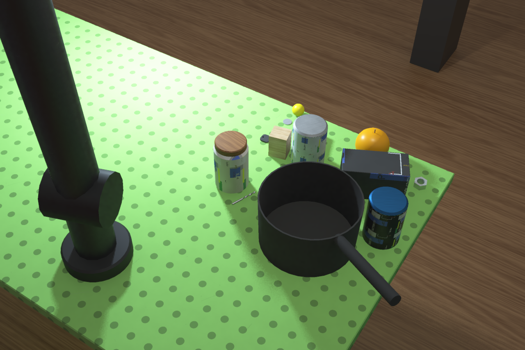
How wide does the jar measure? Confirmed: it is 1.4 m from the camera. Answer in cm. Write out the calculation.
Distance from the camera ≈ 140.0 cm (given)
Opposite edges: (214, 162), (248, 162)
Size in the image = 248 - 214 = 34 px
Focal length ≈ 630 px
Real size = distance from the camera · size in the image / focal length = 140.0 · 34 / 630 = 7.6 cm
